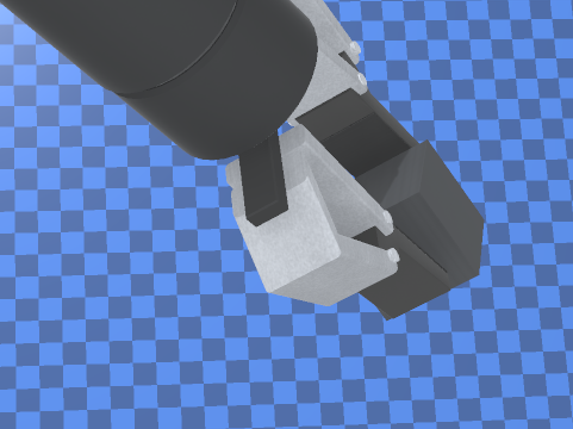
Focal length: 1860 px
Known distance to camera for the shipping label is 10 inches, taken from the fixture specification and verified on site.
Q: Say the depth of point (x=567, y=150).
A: about 33.9 inches
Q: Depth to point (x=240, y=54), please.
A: about 20.7 inches
